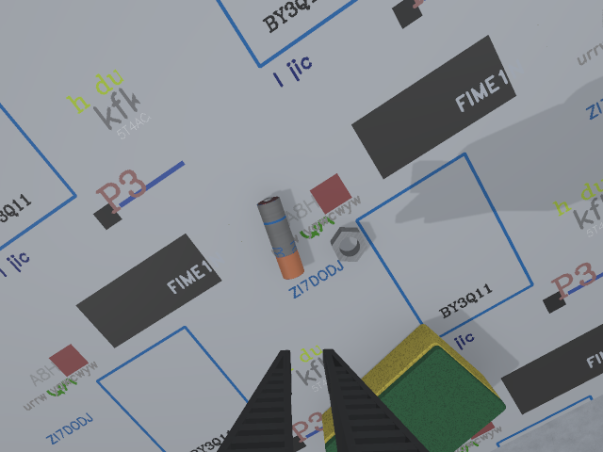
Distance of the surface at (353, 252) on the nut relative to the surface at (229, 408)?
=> Between the surface at (353, 252) on the nut and the surface at (229, 408), the distance is 14.7 centimetres.
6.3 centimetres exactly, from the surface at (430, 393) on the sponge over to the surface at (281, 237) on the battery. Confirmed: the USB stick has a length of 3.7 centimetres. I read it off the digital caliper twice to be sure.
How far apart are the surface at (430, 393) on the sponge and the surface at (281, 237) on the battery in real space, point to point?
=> Measured point to point, the surface at (430, 393) on the sponge and the surface at (281, 237) on the battery are 6.3 centimetres apart.
